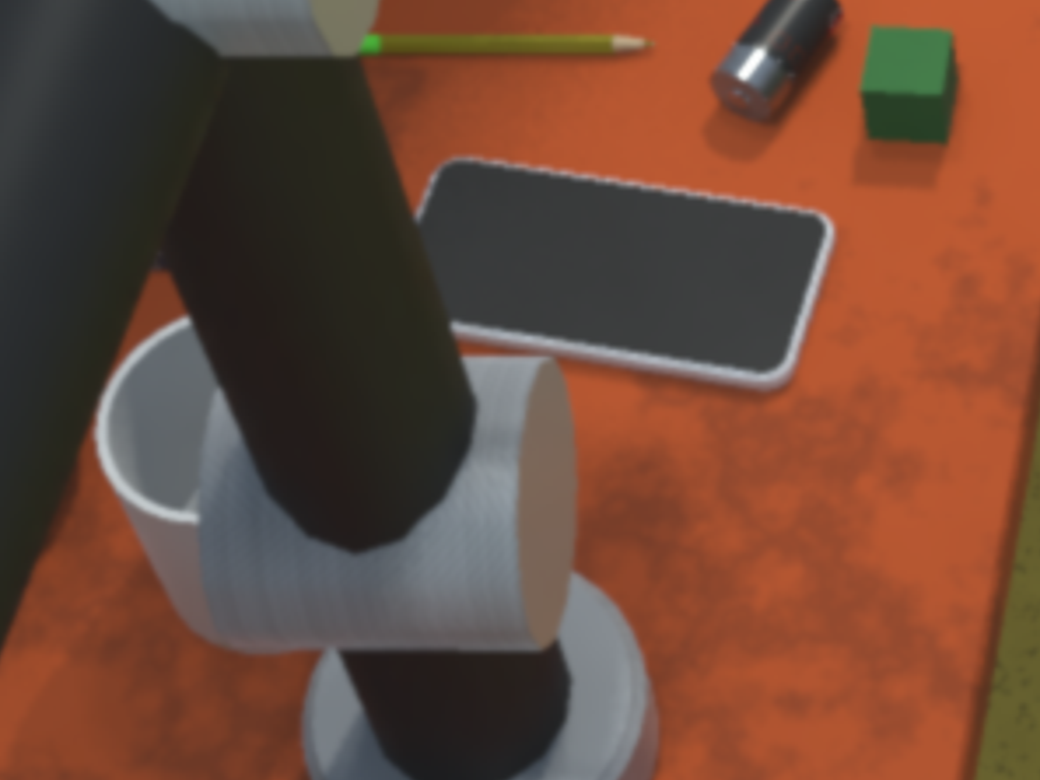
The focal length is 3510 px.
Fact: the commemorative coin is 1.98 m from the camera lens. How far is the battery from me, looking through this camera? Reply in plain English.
1.24 m from the camera.

